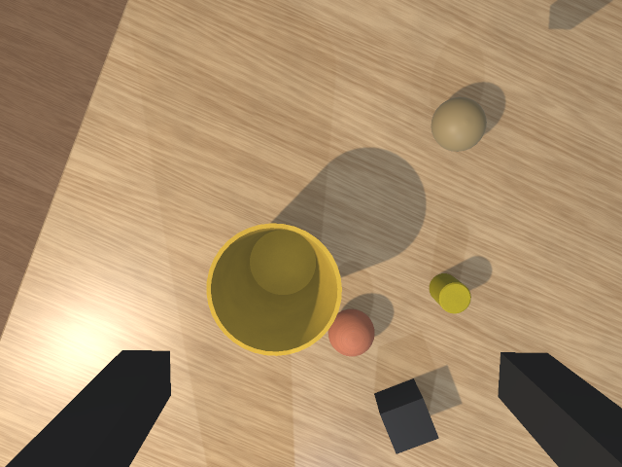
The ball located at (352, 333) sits 401 mm from the camera.
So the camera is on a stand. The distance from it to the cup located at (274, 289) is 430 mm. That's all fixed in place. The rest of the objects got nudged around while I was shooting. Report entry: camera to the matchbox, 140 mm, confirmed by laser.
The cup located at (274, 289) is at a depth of 430 mm.
